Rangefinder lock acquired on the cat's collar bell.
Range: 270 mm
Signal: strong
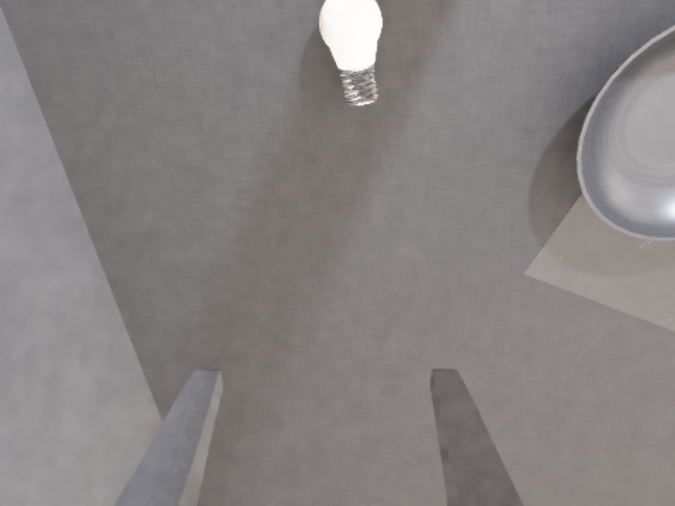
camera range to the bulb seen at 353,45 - 355 mm
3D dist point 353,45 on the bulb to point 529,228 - 226 mm
